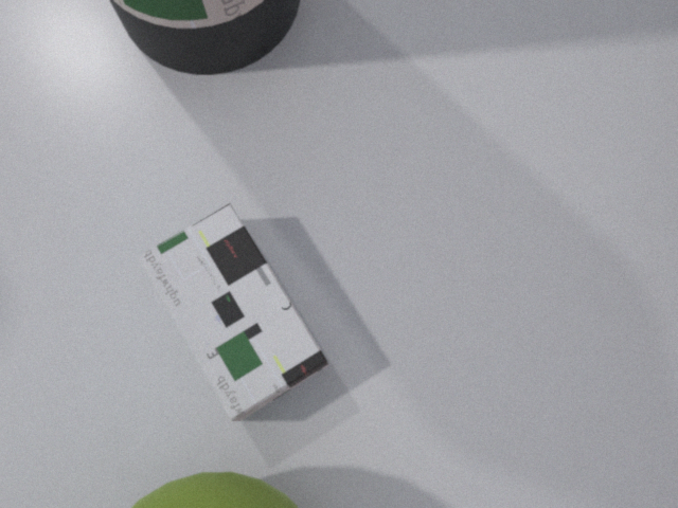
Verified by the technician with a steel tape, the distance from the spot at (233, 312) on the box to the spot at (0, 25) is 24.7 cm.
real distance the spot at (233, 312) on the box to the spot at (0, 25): 24.7 cm.
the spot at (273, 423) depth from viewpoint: 37.9 cm.
